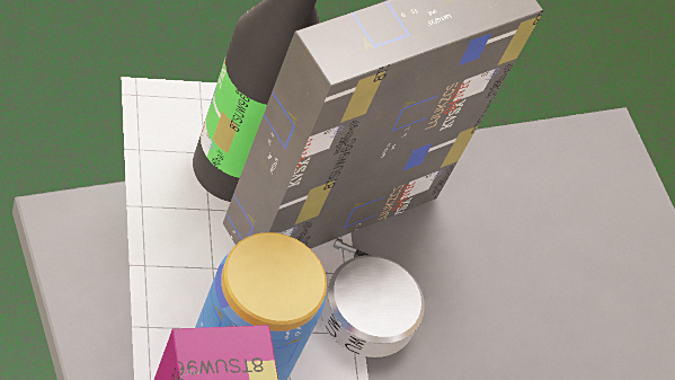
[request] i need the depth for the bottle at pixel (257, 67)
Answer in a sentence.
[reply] Seen from the camera, the bottle at pixel (257, 67) lies at a depth of 1.34 meters.
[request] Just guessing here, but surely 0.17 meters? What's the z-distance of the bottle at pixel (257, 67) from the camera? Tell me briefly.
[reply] The depth of the bottle at pixel (257, 67) is 1.34 meters.
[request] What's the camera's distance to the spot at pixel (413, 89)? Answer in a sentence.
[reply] The camera sees the spot at pixel (413, 89) at a depth of 1.31 meters.
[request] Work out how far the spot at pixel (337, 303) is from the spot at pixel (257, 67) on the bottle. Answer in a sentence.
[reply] The vector from the spot at pixel (257, 67) on the bottle to the spot at pixel (337, 303) has a length of 0.22 meters.
